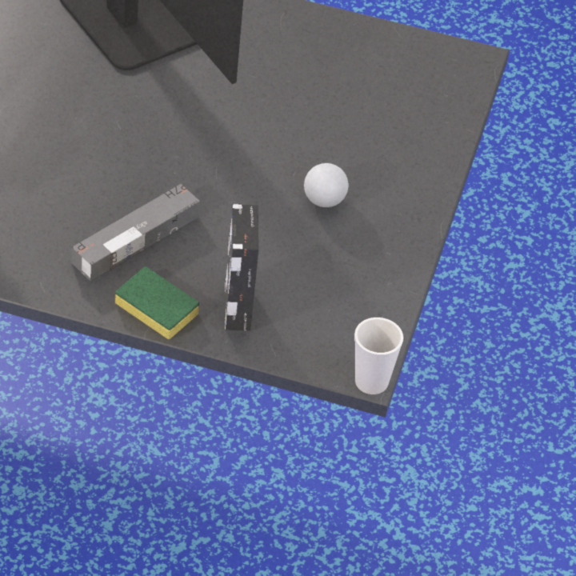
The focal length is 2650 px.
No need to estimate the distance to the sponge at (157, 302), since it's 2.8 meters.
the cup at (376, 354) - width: 0.04 meters
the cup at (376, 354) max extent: 0.08 meters
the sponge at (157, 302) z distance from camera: 2.8 meters
